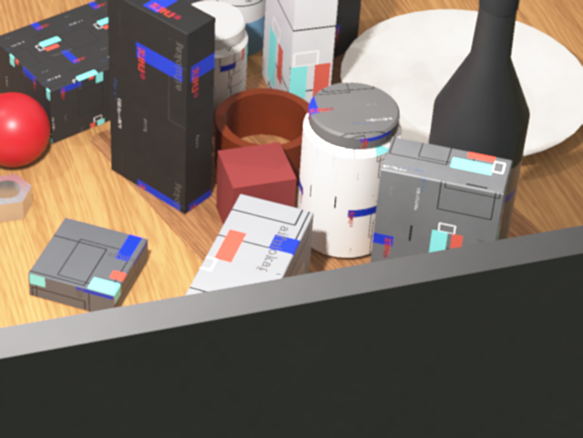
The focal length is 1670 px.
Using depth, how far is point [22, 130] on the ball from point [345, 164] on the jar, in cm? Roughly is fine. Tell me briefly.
30 cm

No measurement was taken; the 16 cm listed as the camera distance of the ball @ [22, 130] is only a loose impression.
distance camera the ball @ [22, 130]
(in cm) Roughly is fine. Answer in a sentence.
The depth is 147 cm.

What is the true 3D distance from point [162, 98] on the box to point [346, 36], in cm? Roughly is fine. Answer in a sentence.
They're about 31 cm apart.

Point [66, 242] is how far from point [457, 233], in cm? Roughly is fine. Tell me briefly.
Around 34 cm, point to point.

